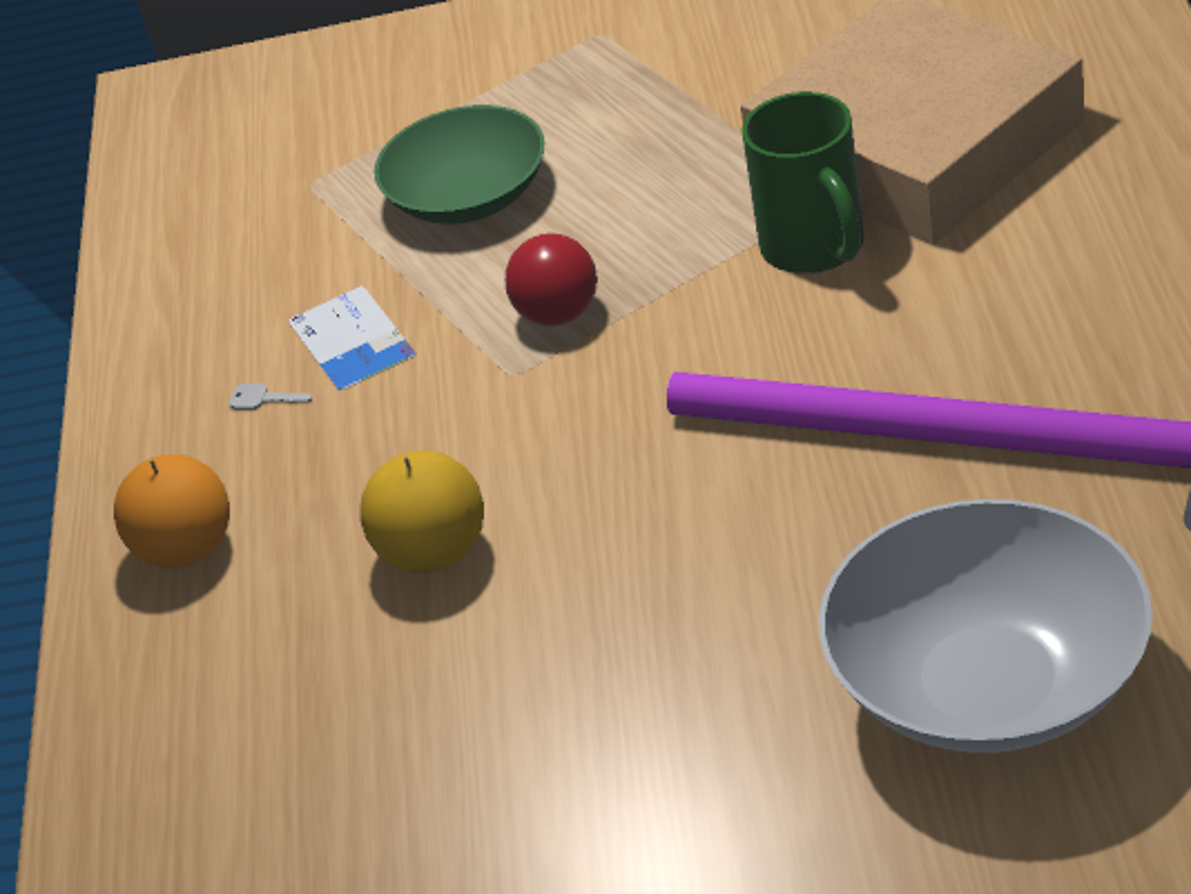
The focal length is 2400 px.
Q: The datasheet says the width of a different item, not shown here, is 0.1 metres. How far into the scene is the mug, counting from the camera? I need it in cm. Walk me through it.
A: Real size ≈ 6.3 cm
Edge pixels: (751, 188), (857, 176)
Apparent size = √((857 - 751)² + (188 - 176)²) = 107 px
Depth = focal length · real size / apparent size = 2400 · 6.3 / 107 = 141.3 cm
